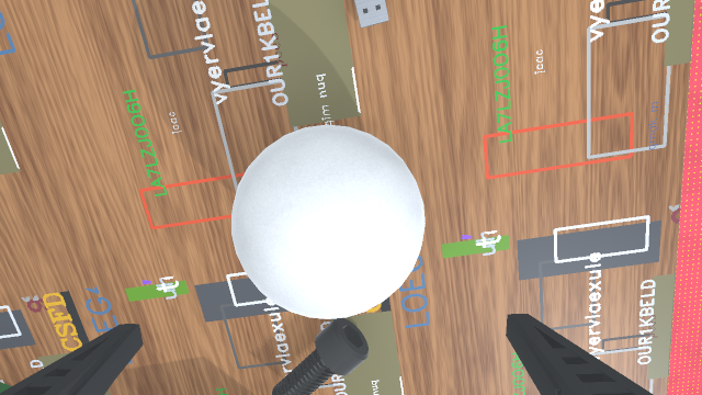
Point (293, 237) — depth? ~13cm
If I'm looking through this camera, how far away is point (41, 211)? ~20.7cm
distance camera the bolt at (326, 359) ~20.2cm
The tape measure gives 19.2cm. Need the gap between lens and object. 19.2cm
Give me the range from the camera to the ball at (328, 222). ~12.2cm
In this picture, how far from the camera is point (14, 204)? ~19.7cm
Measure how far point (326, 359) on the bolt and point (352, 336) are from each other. ~2cm
